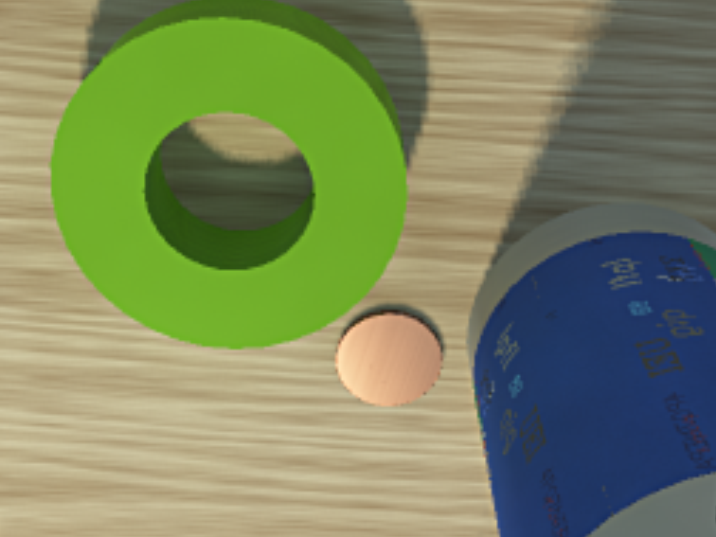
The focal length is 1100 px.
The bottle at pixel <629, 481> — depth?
Approximately 15.2 centimeters
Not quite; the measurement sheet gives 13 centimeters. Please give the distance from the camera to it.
13 centimeters
